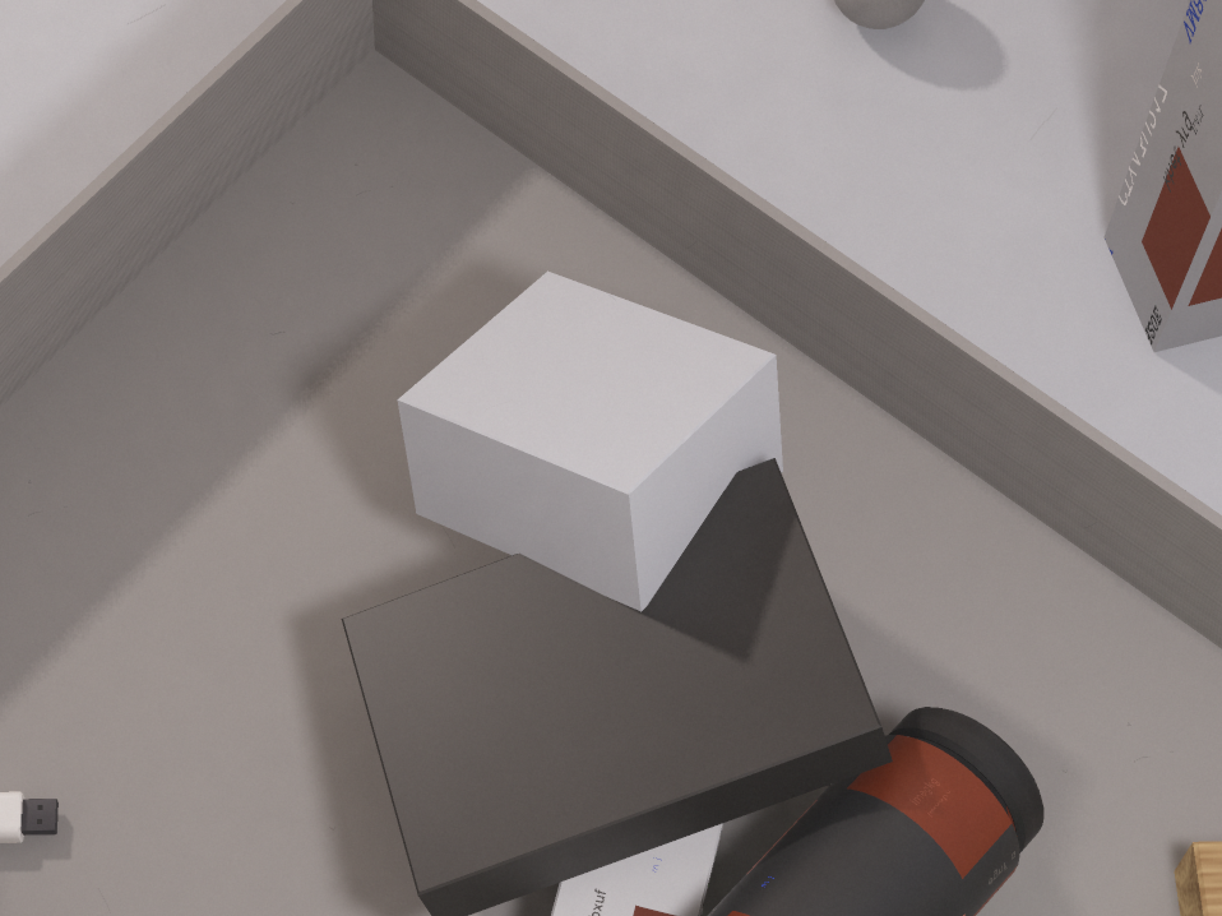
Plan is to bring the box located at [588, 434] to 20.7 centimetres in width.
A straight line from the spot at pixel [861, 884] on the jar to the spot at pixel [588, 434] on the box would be 17.3 centimetres long.
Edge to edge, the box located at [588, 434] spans 10.7 centimetres.
